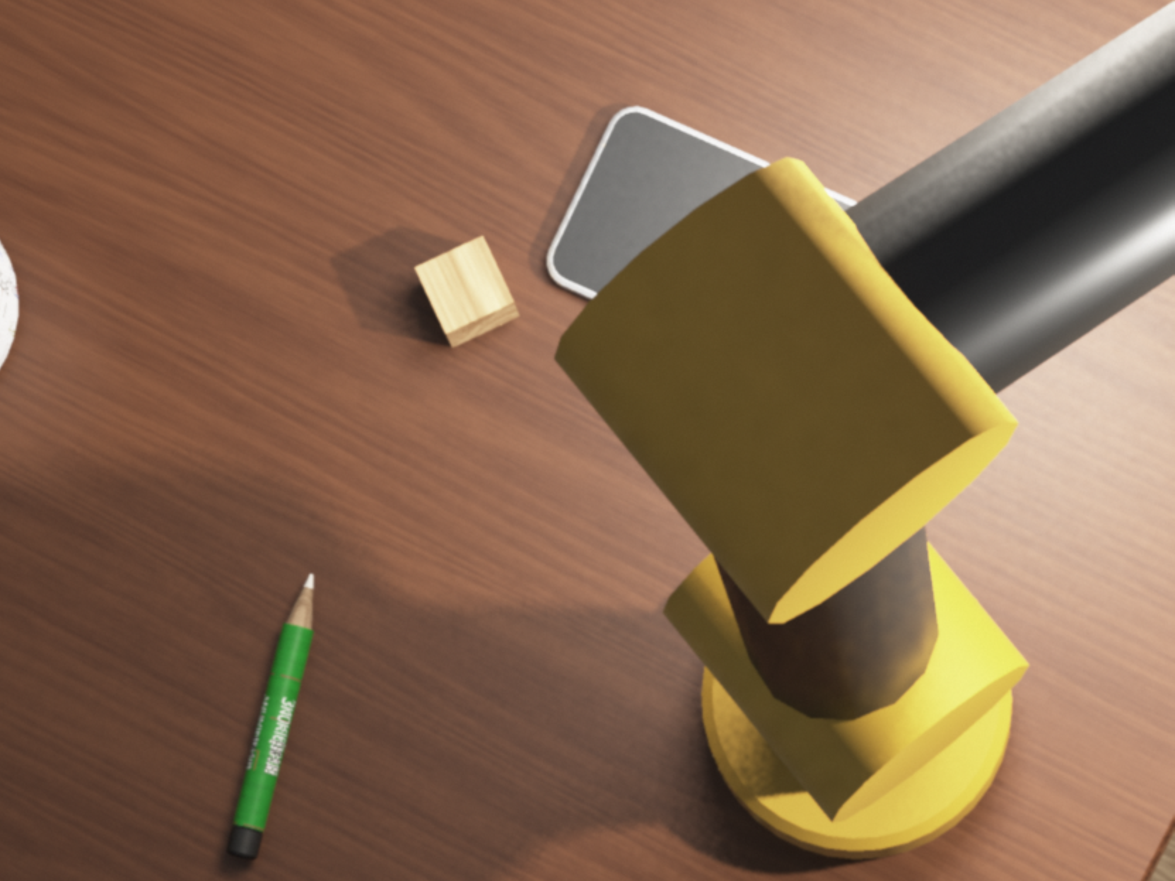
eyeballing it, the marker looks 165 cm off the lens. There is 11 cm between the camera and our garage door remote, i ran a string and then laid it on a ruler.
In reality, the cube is 3 cm wide.
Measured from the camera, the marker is 239 cm away.
